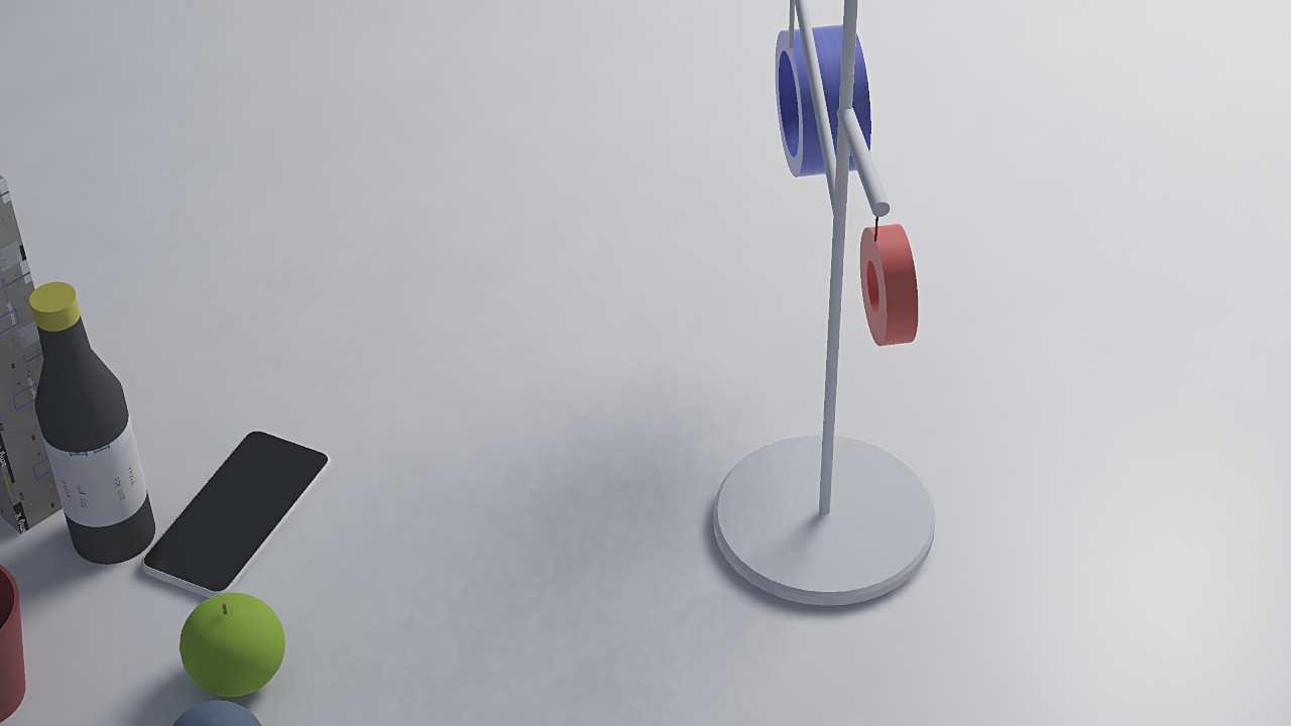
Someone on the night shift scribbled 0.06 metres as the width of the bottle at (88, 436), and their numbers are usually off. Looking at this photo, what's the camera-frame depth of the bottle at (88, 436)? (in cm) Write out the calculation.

Actual size ≈ 5.9 cm
Edge pixels: (41, 433), (127, 412)
Apparent size = √((127 − 41)² + (433 − 412)²) = 89 px
Focal length ≈ 2320 px
Distance = focal length × actual size ÷ apparent size = 2320 × 5.9 ÷ 89 = 153.8 cm
